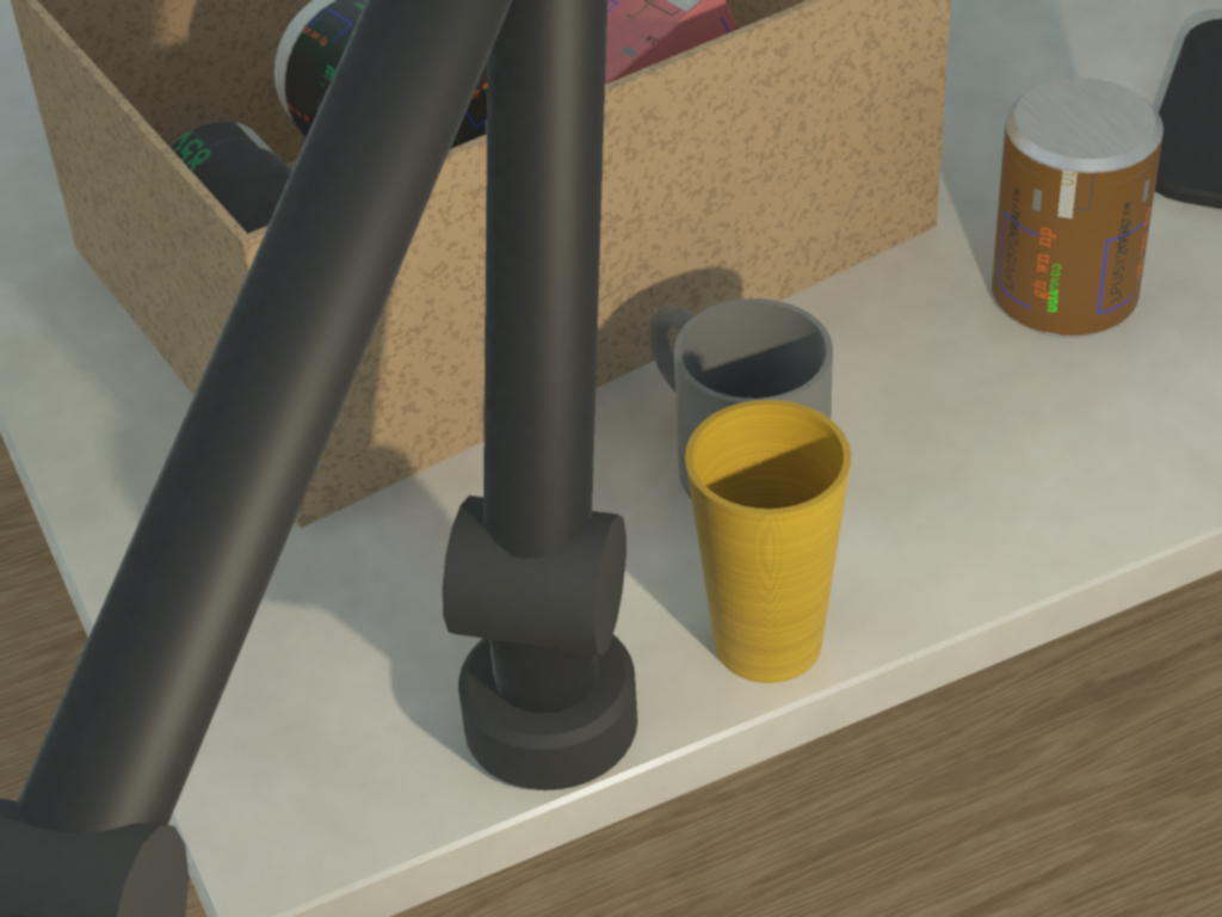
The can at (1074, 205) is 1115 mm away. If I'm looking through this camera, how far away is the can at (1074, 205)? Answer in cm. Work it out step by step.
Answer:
Depth ≈ 111.5 cm (from the question)
There's nothing to calculate: the depth is 111.5 cm.
